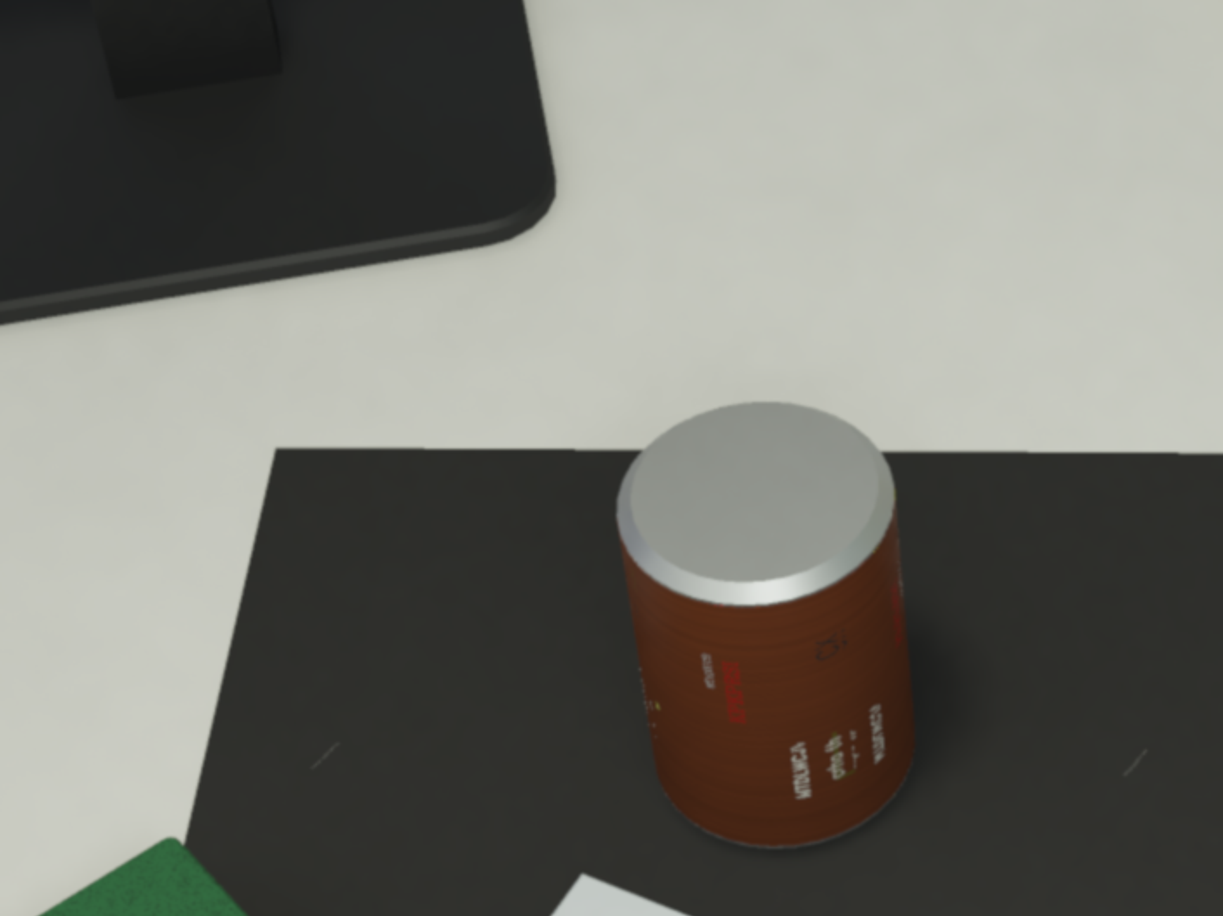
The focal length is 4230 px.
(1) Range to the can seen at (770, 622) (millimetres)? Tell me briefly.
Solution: Depth: 1106mm.
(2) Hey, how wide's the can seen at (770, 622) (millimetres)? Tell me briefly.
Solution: Something like 72mm.
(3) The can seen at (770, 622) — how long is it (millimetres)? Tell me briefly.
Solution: 126mm.
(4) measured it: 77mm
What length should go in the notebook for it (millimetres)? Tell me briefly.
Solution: 77mm end to end.
